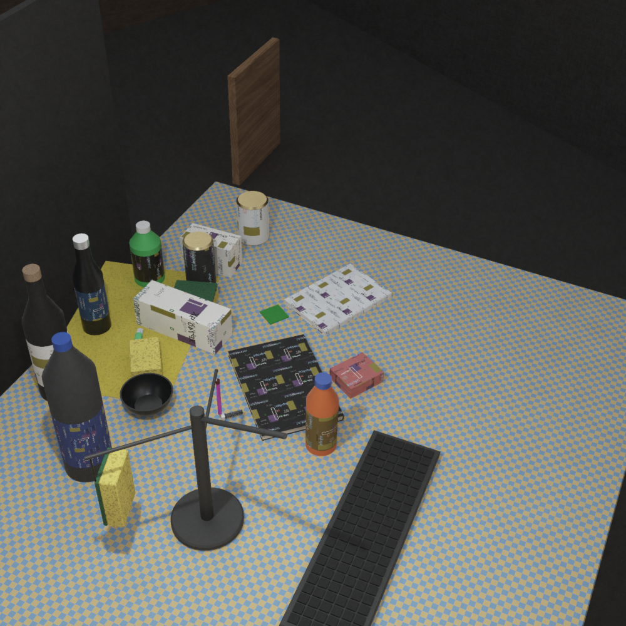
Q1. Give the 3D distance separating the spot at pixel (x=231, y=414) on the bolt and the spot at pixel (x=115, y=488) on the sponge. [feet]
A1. 1.3 ft or so.

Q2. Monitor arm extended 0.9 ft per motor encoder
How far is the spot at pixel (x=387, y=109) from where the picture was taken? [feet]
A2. It's roughly 13.5 ft from the lens.

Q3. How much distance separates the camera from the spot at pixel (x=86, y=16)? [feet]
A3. About 7.1 ft from the camera.

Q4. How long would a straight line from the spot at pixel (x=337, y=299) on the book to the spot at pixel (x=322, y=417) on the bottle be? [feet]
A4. ~1.4 ft

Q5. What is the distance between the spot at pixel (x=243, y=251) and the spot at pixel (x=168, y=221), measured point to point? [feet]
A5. approx 4.6 ft

